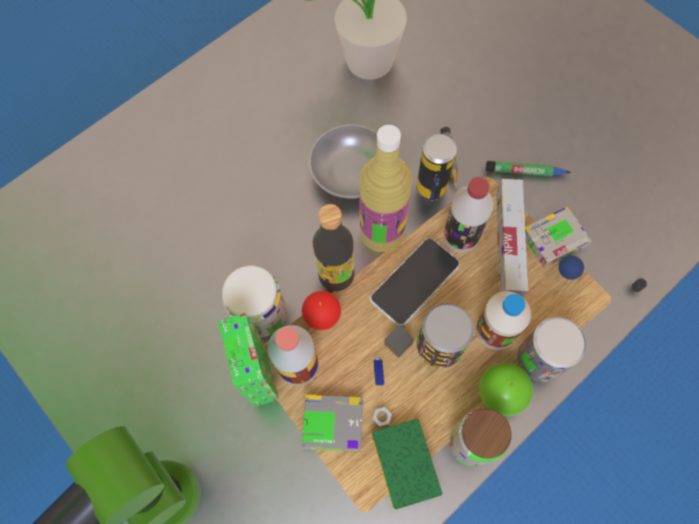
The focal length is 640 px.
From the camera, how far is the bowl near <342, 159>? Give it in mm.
1143 mm
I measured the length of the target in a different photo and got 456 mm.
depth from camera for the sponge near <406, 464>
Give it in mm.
923 mm
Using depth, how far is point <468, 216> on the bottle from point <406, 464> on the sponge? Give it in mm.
374 mm
